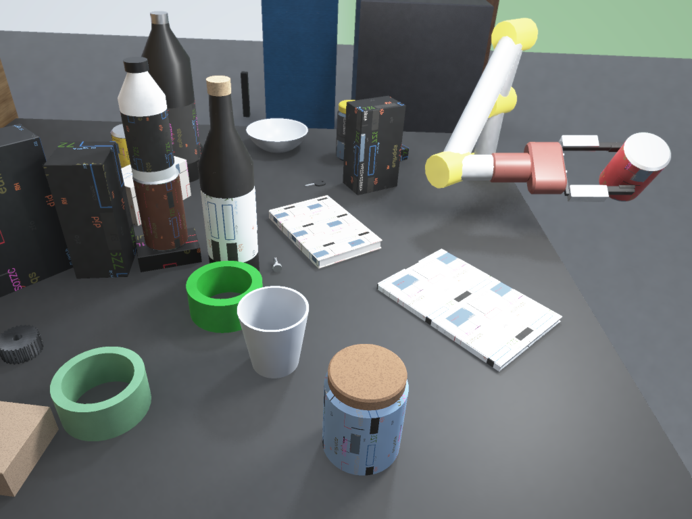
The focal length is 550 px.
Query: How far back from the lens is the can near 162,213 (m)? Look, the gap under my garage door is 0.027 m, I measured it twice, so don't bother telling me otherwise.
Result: 0.809
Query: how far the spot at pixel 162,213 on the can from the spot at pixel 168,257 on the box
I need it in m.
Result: 0.079
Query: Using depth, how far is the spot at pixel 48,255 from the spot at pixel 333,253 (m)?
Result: 0.43
